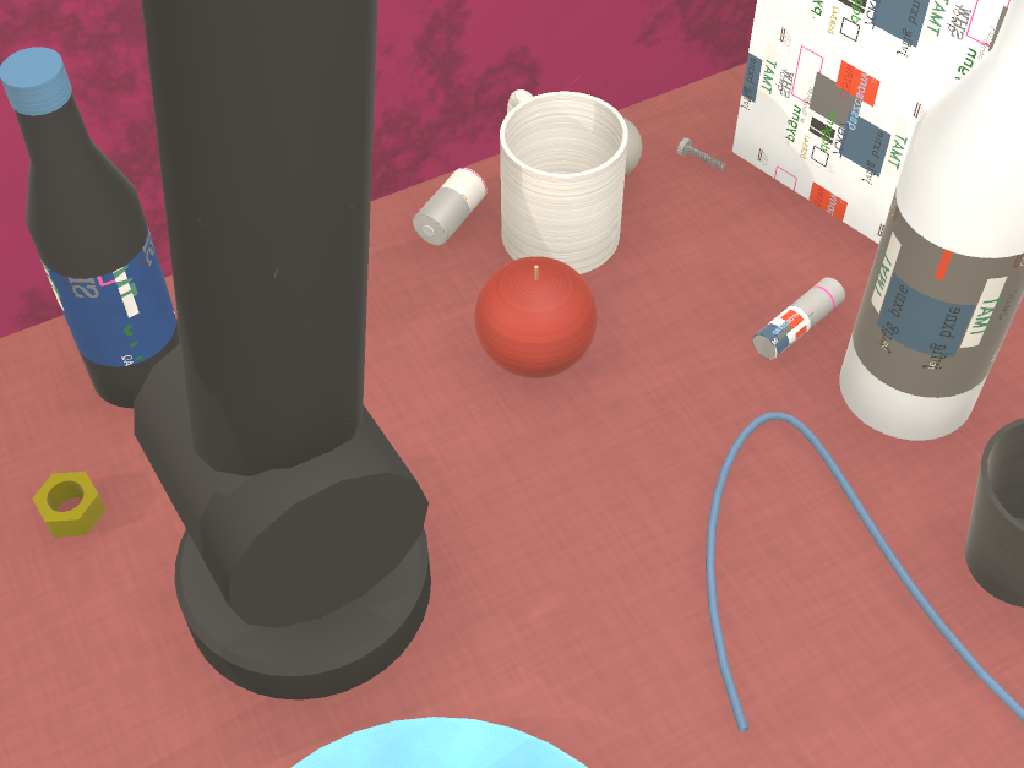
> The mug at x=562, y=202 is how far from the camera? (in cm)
79.1
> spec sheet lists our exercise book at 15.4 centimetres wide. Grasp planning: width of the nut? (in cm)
3.2
